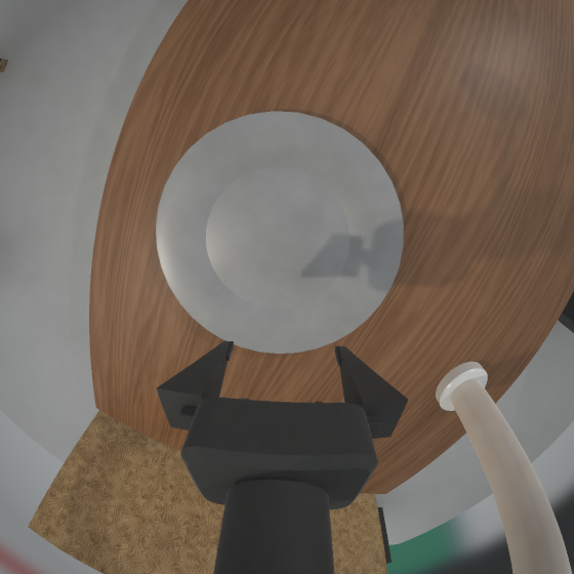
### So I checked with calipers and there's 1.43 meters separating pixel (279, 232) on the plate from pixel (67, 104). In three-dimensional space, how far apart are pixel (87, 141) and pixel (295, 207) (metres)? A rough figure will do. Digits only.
1.21

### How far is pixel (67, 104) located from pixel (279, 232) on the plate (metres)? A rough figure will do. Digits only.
1.43

